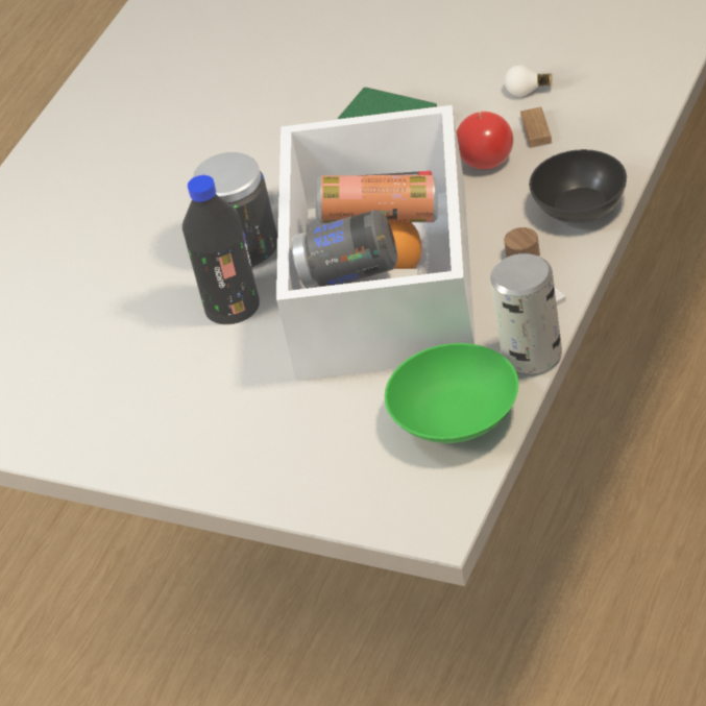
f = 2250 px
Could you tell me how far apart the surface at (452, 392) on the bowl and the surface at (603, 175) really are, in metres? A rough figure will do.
approx. 0.4 meters
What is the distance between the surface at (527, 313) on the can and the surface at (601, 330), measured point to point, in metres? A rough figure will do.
approx. 1 meter
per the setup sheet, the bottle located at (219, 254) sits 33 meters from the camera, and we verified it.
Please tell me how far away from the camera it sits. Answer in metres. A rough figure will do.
I think there's been a mix-up: it looks like 2.5 meters, not 33 meters.
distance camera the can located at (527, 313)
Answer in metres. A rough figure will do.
approx. 2.4 meters
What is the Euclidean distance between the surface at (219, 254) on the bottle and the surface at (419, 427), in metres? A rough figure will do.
approx. 0.3 meters
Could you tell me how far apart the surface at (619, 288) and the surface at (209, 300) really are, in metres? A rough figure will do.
approx. 1.1 meters
